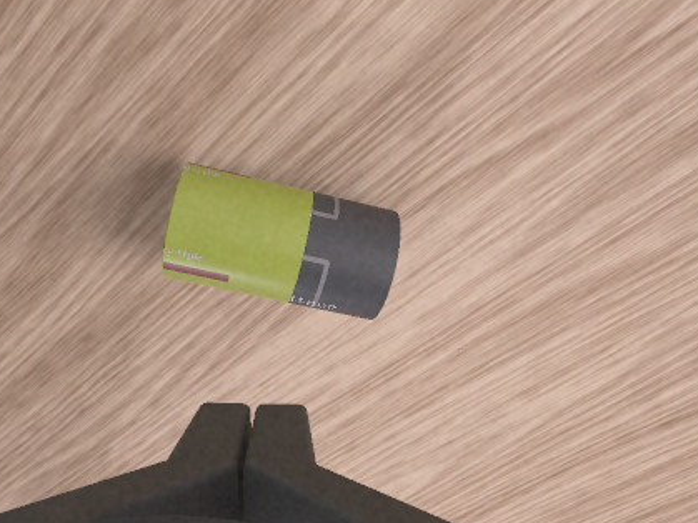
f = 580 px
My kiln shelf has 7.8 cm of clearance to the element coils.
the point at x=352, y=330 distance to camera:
20.6 cm
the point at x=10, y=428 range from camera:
22.8 cm
